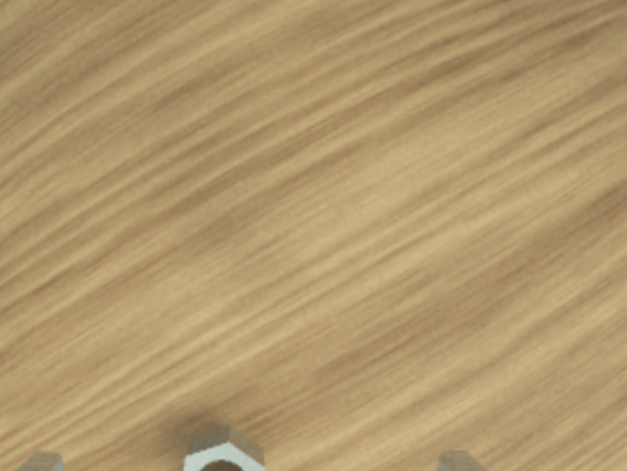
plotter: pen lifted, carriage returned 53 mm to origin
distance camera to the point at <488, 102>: 171 mm
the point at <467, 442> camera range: 181 mm
